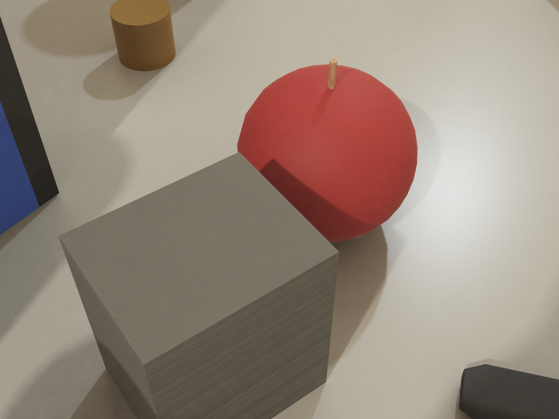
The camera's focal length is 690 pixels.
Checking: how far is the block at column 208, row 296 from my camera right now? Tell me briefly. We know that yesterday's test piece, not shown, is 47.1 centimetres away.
Roughly 16 centimetres from the viewpoint.

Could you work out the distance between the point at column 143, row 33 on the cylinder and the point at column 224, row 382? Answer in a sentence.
It comes to 19.2 centimetres.

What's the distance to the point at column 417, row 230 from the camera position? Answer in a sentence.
The point at column 417, row 230 sits about 26 centimetres away.

